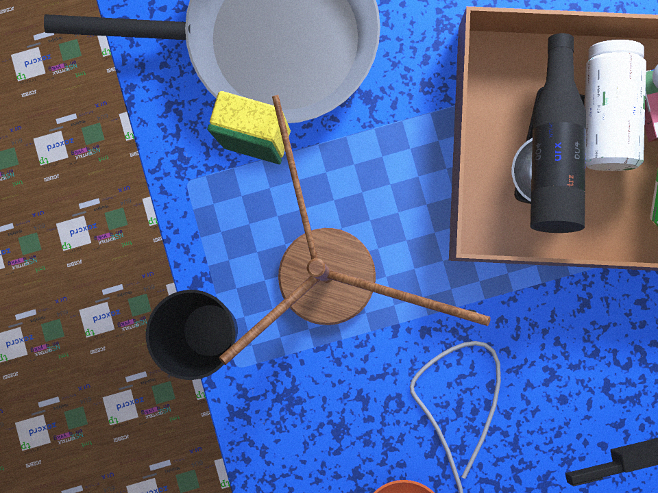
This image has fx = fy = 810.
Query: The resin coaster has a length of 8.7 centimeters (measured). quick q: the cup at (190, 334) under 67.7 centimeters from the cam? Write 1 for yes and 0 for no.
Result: 0
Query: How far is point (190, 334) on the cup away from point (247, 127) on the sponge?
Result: 30.1 centimeters
